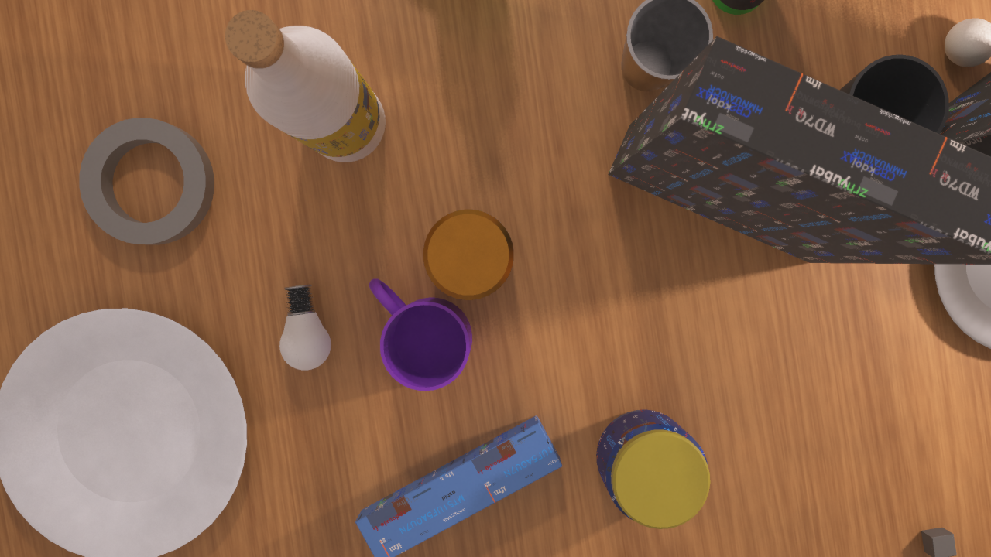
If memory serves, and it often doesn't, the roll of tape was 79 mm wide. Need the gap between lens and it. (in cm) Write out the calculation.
True size ≈ 12.1 cm
Edges: (79, 181), (214, 181)
Size in pixels = 214 − 79 = 135 px
Focal length ≈ 840 px
Distance from the camera = focal length × true size ÷ size in pixels = 840 × 12.1 ÷ 135 = 75.3 cm
